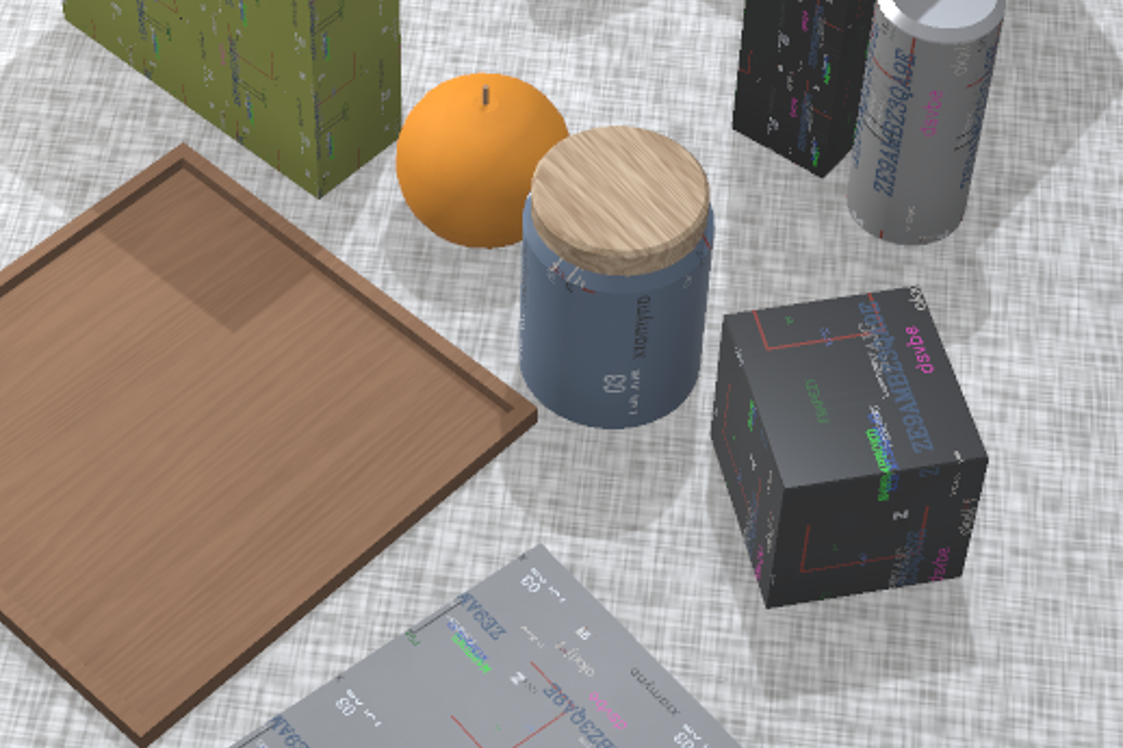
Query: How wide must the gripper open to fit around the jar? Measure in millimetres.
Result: Roughly 75 millimetres.
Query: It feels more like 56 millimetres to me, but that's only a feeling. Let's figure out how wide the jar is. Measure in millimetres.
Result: I'd estimate 75 millimetres.
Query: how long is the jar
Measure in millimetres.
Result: Probably 128 millimetres.
